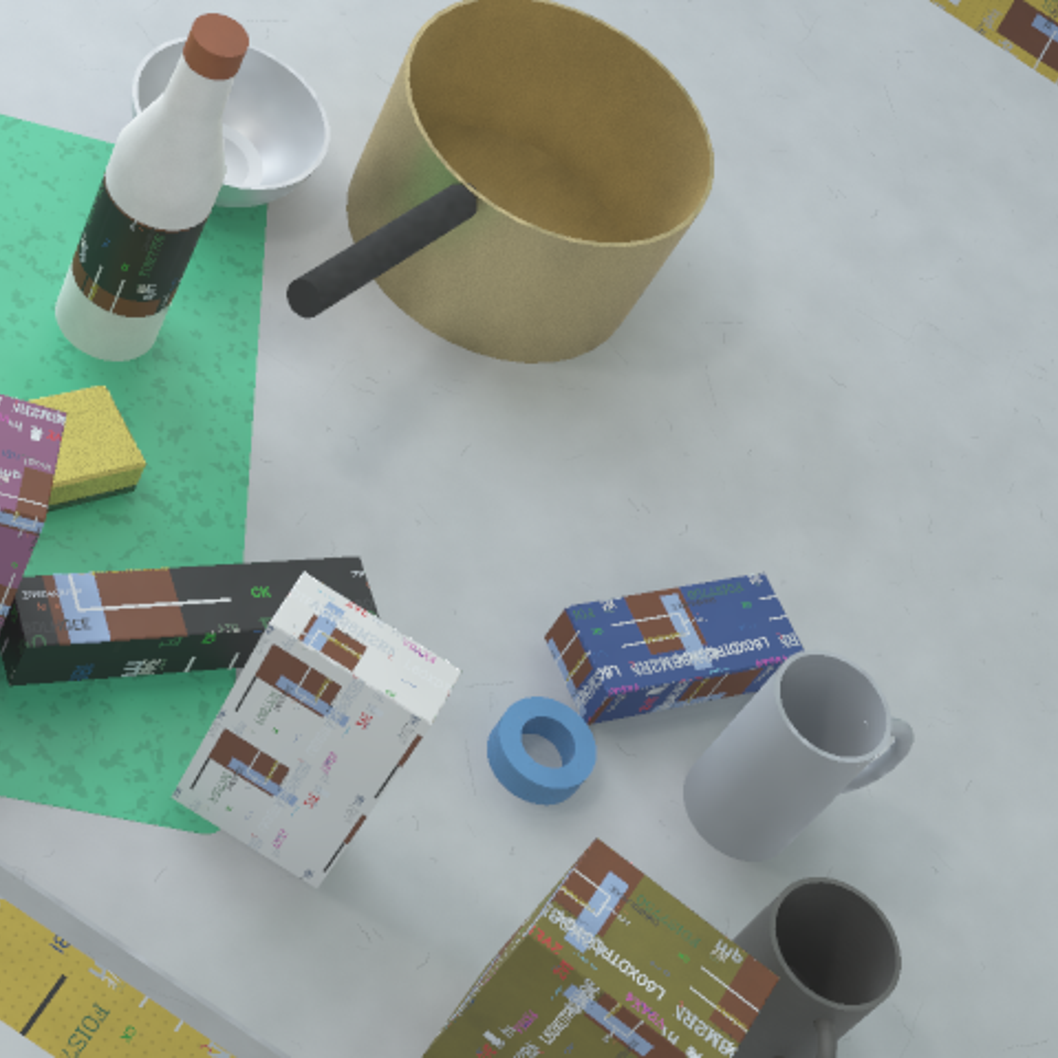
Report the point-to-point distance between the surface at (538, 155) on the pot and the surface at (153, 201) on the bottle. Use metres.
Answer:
About 0.4 metres, straight-line.
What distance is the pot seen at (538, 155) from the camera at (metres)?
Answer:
About 1.64 metres.
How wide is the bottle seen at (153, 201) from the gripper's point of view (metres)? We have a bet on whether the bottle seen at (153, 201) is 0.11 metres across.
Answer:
It measures about 0.06 metres.
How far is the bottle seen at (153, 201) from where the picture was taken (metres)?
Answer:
The depth is 1.31 metres.
